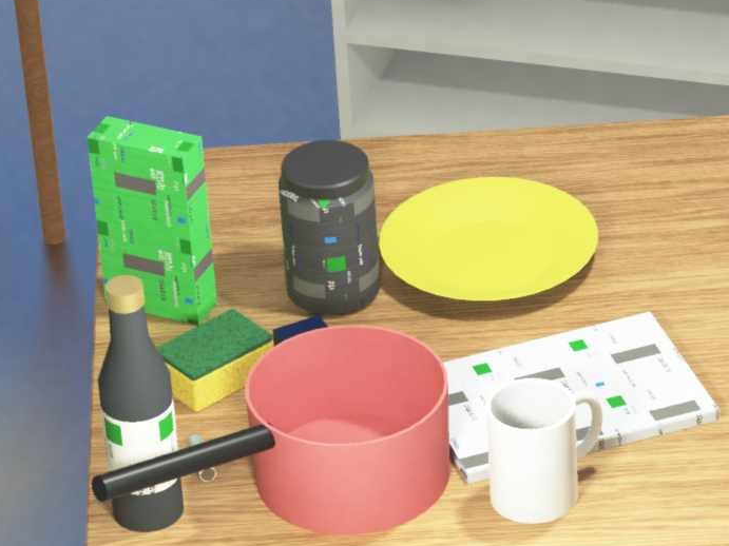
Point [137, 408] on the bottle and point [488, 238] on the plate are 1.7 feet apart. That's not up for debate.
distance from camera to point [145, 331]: 10.7 feet
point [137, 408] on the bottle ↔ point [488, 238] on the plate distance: 1.7 feet
